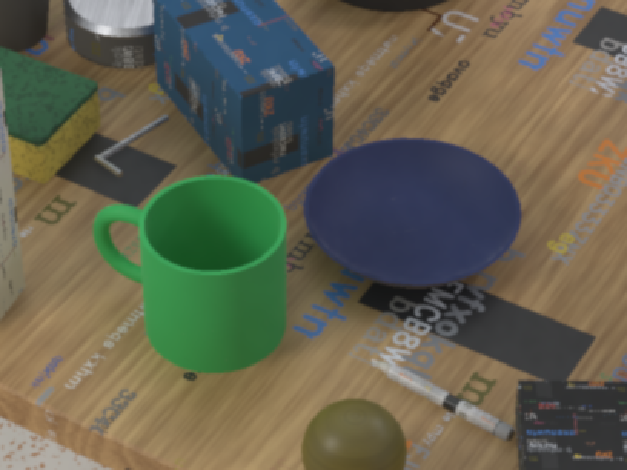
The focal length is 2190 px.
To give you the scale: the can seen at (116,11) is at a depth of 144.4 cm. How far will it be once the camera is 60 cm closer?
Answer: That would be 84.4 cm.
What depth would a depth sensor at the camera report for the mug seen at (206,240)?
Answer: Depth: 129.1 cm.
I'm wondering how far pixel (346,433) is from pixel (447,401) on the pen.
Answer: Straight line: 10 cm.
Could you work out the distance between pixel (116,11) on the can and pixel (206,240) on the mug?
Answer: It comes to 22.5 cm.
